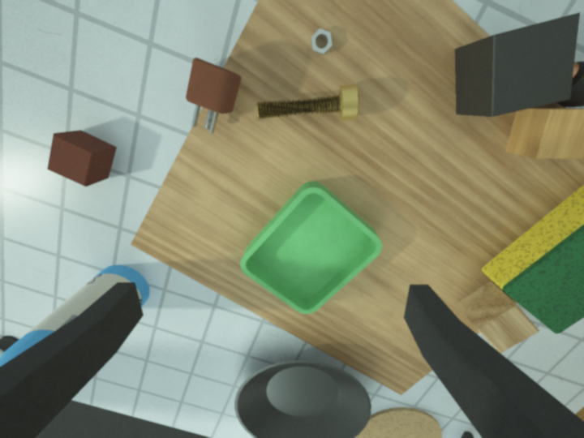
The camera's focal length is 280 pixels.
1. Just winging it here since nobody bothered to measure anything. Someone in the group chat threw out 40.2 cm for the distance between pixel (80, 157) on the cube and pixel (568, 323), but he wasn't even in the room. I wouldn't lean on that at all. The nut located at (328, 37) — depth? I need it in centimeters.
18.7
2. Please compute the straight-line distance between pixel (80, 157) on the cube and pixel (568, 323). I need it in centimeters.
39.9
